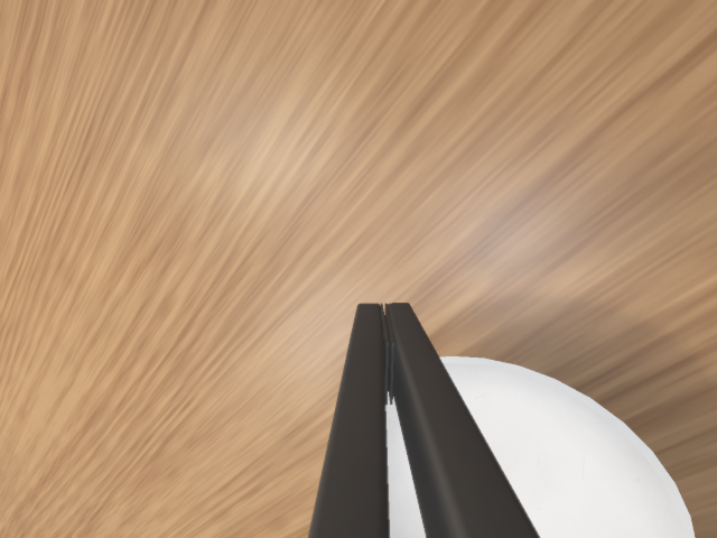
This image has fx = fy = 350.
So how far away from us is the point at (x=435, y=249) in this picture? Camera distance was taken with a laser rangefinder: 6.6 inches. 6.6 inches.
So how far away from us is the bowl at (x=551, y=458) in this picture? 6.3 inches.
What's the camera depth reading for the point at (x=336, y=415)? 2.9 inches.
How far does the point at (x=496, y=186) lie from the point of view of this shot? 6 inches.
